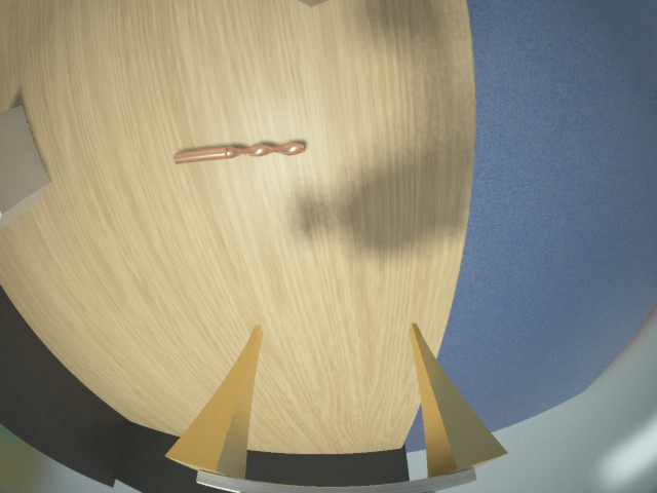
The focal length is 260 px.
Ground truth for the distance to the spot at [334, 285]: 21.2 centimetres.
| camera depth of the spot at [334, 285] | 21.2 centimetres |
